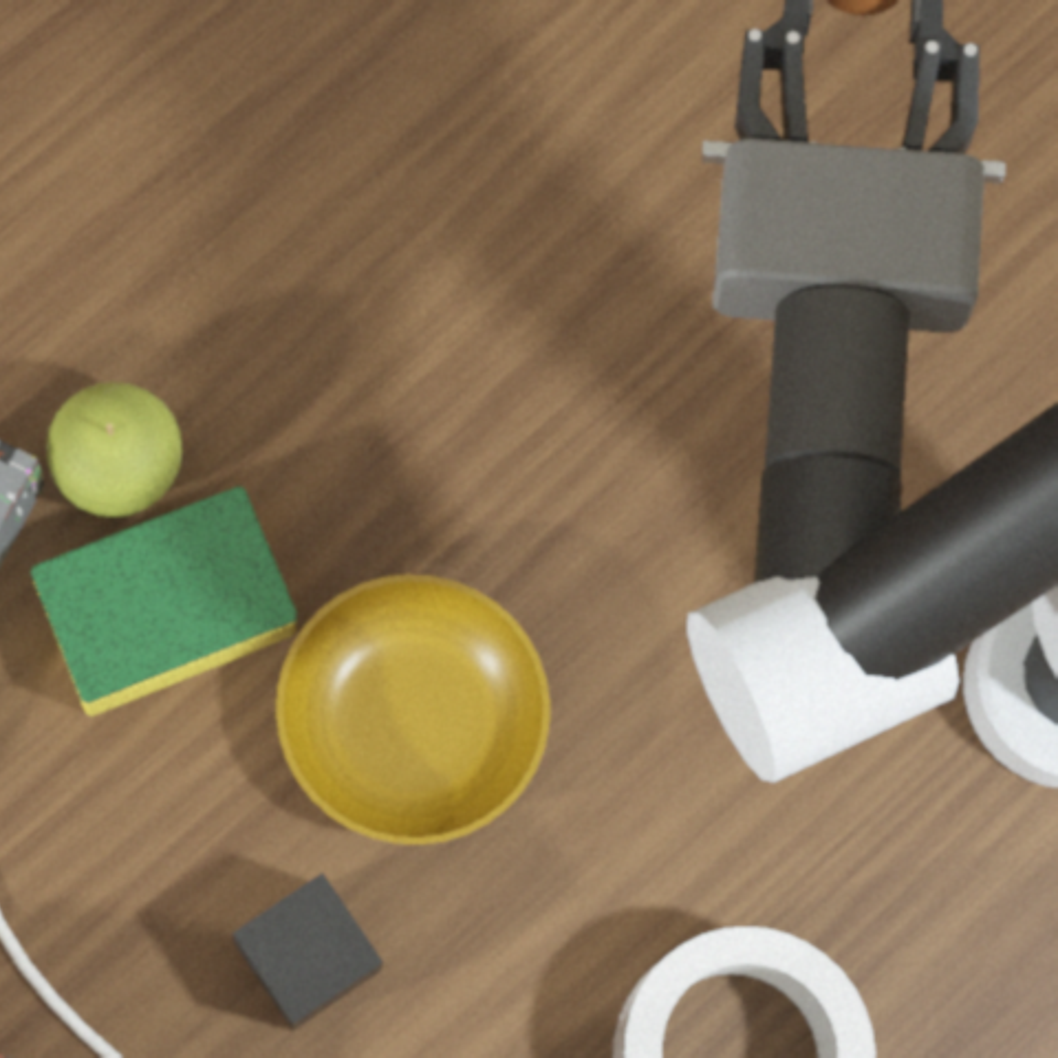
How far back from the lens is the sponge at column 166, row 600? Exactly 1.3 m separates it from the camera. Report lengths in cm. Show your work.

Depth = 130.0 cm (your figure)
So the depth is 130.0 cm.
